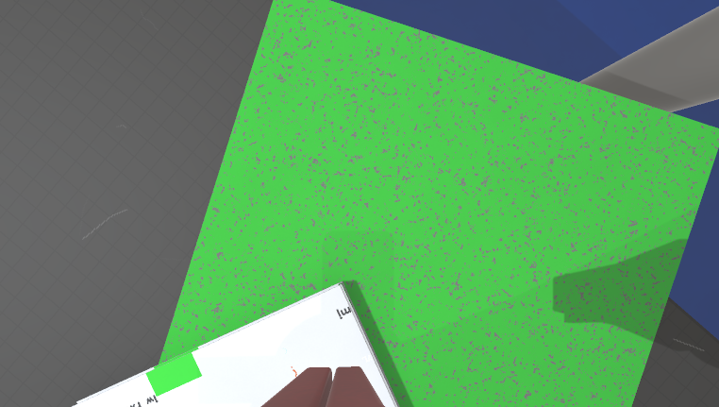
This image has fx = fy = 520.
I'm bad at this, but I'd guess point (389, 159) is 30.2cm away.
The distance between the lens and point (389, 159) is 26.3cm.
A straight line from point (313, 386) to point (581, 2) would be 120.7cm long.
